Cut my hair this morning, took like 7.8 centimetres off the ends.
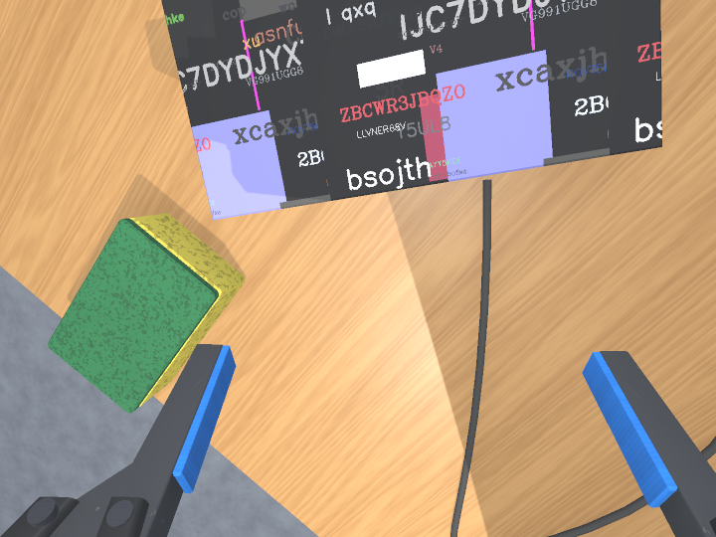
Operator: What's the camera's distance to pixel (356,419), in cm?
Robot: Depth: 26.4 centimetres.
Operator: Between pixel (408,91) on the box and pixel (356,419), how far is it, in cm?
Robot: Just about 20 centimetres.
